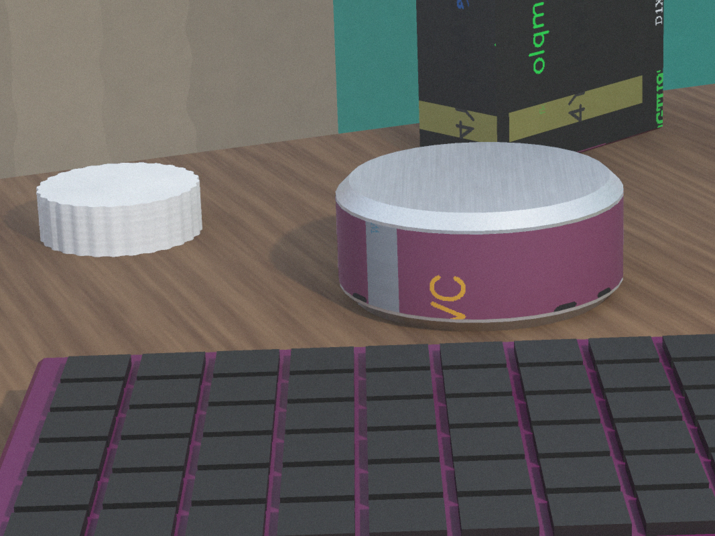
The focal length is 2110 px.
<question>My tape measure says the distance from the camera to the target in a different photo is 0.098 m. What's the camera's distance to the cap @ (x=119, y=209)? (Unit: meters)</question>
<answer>0.67</answer>
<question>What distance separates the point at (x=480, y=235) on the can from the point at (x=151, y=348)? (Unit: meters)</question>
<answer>0.098</answer>
